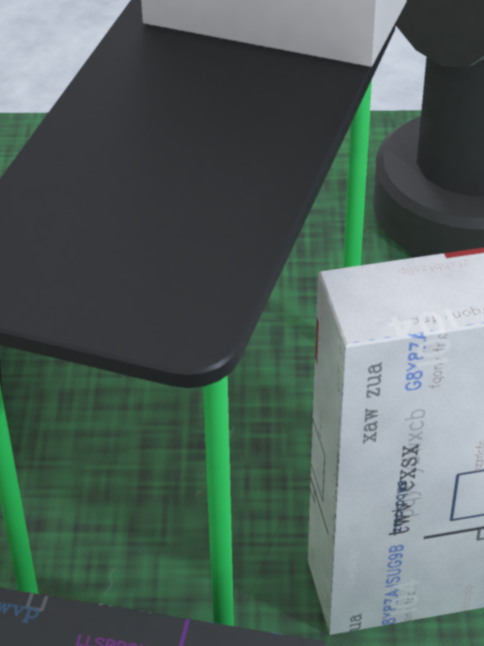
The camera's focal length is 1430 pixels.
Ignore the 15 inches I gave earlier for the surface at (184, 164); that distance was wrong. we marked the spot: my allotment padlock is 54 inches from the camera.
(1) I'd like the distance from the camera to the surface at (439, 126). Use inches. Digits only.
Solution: 28.6
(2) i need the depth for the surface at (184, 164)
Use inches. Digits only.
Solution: 20
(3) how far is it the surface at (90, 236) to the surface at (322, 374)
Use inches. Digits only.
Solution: 4
